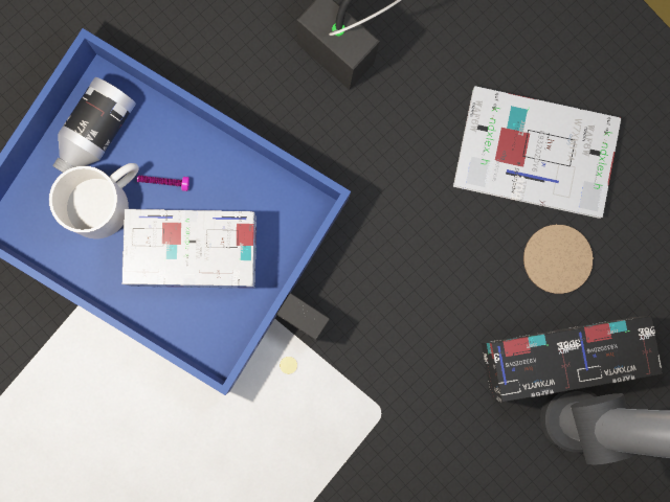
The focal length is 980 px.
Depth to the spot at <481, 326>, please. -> 1.3 m
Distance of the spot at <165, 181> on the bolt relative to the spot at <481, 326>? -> 0.46 m
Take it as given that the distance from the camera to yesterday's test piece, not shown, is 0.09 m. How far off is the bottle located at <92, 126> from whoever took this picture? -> 1.24 m
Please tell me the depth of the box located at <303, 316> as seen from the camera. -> 1.22 m
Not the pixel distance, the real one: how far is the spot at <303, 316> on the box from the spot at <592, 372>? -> 0.37 m
